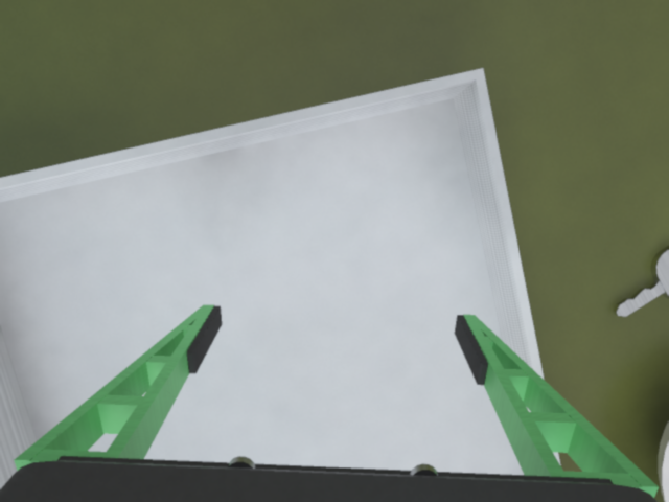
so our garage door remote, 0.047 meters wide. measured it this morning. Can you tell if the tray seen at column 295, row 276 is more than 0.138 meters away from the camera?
Yes.
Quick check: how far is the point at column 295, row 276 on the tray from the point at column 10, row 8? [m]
Estimated: 0.159 meters.
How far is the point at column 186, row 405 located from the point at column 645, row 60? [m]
roughly 0.256 meters
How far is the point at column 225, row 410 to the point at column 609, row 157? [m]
About 0.208 meters.
